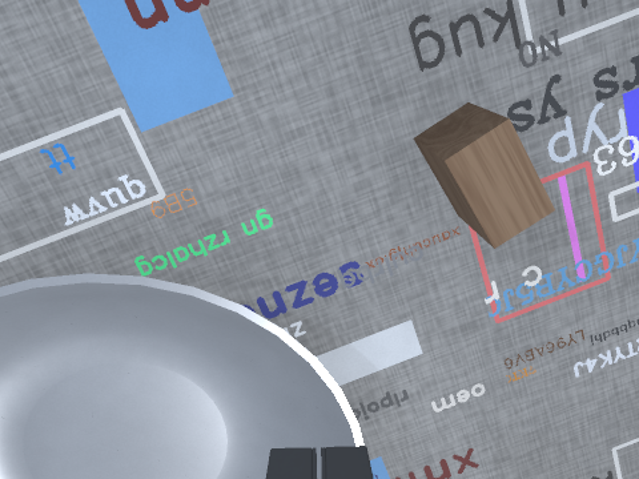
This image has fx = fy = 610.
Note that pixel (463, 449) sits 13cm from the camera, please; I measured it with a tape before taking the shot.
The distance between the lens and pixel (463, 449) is 13cm.
